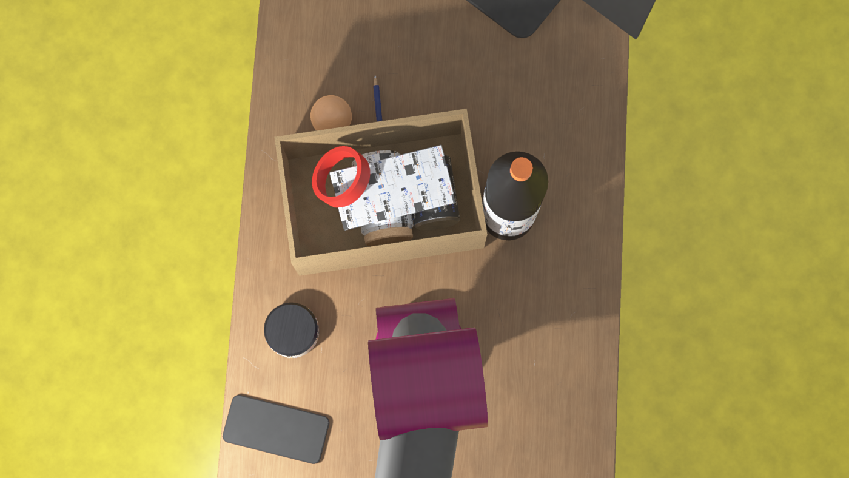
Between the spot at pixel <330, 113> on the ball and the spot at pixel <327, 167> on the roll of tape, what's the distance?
approximately 0.1m
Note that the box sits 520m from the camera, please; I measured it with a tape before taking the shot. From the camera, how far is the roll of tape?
approximately 1.98m
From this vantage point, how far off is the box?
520m can't be right. It looks like about 1.95m.
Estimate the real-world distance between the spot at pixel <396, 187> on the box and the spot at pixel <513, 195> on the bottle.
approximately 0.23m
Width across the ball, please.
approximately 0.06m
